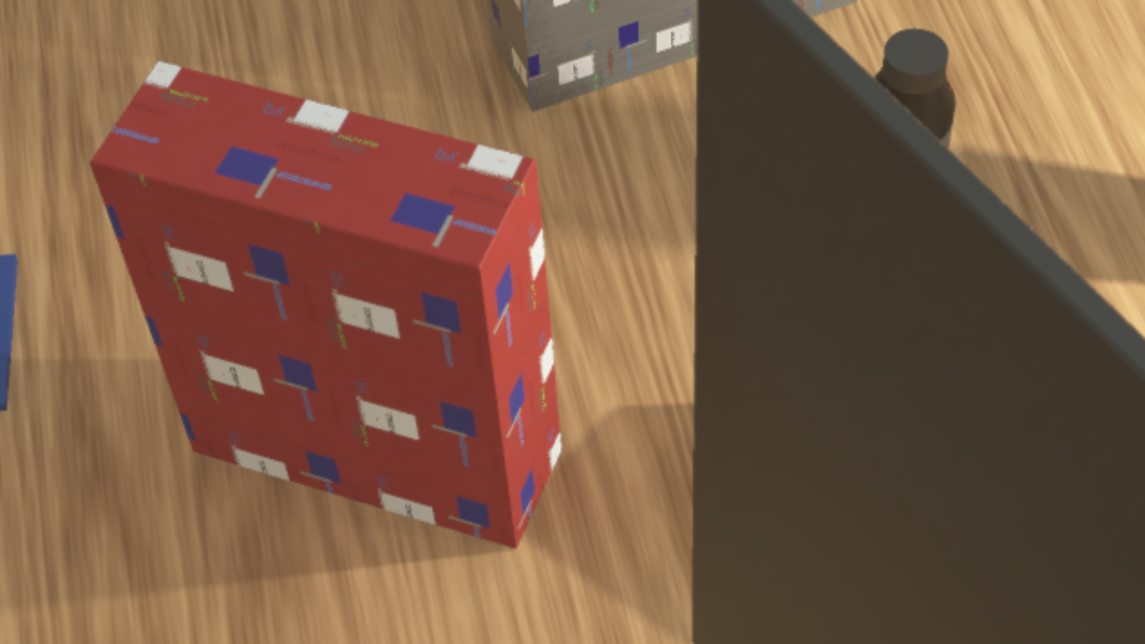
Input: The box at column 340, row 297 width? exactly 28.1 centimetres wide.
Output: 28.1 centimetres.
